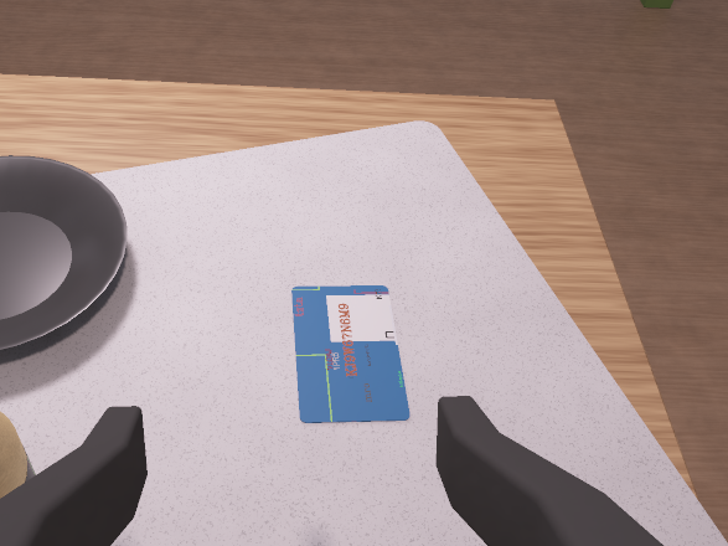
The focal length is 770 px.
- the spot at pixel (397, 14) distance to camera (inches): 86
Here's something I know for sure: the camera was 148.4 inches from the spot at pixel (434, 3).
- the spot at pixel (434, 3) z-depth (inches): 148.4
